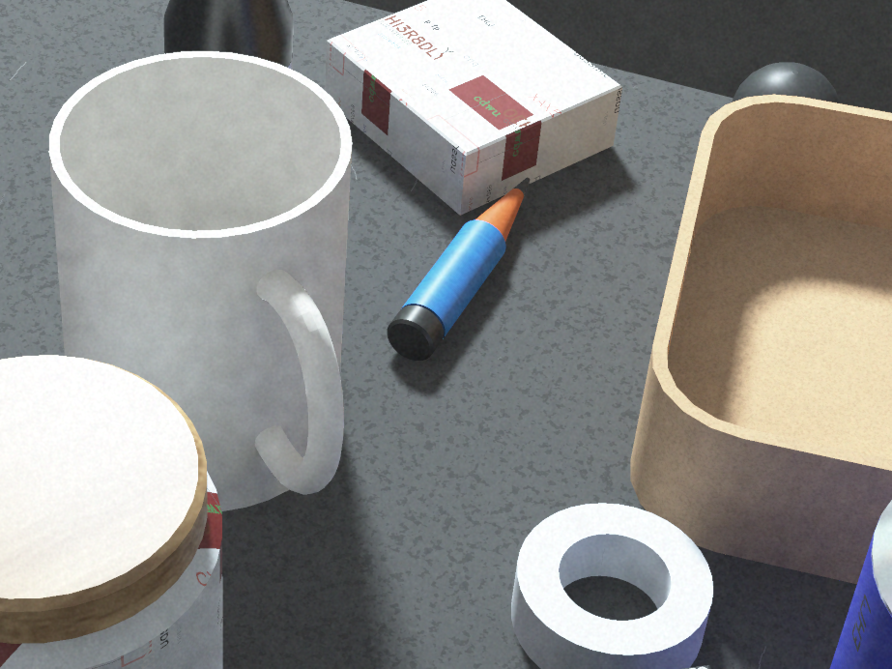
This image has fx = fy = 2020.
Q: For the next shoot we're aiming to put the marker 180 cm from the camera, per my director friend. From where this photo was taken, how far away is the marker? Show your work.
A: Physical span ≈ 1.7 cm
Edge pixels: (445, 251), (484, 281)
Apparent span = sqrt((484 - 445)^2 + (281 - 251)^2) = 49 px
Distance = focal length * physical span / apparent span = 2020 * 1.7 / 49 = 70.1 cm
